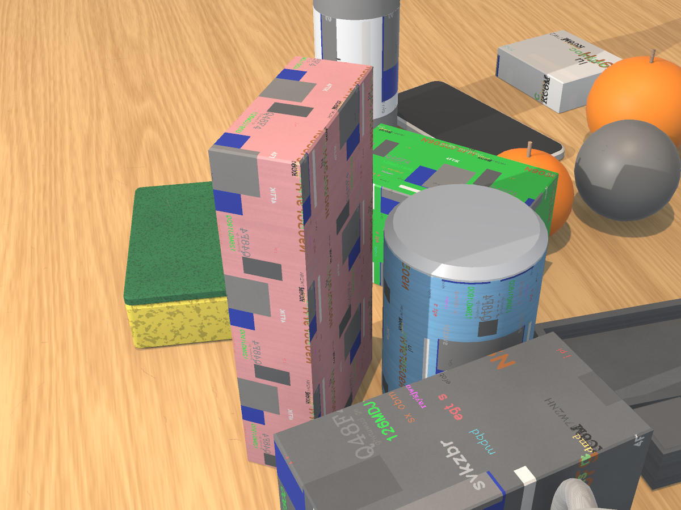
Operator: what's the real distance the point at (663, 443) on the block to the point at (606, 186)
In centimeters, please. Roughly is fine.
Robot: 20 cm
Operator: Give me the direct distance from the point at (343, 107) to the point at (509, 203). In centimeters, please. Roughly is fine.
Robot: 10 cm
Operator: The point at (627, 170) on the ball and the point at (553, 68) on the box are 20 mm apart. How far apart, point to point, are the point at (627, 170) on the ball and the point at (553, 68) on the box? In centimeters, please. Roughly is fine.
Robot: About 20 cm, going by the photo. Is 20 mm a typo?
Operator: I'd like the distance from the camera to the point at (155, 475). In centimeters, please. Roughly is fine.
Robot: 42 cm
